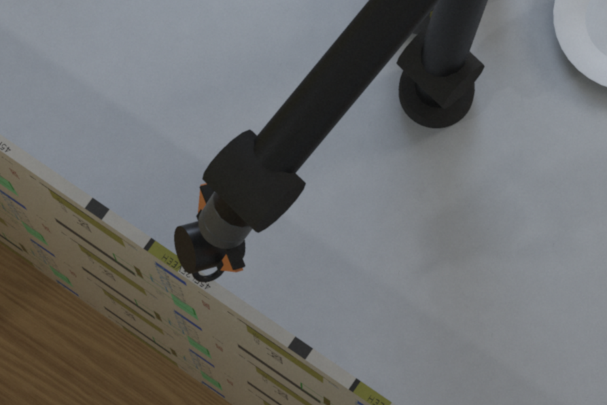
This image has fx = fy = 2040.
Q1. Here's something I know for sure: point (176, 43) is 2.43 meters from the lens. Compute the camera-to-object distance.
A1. 2.43 meters

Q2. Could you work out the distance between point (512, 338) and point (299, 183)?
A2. around 0.5 meters

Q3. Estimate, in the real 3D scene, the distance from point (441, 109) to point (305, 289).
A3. around 0.26 meters

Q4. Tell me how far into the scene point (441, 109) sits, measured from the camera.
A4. around 2.38 meters

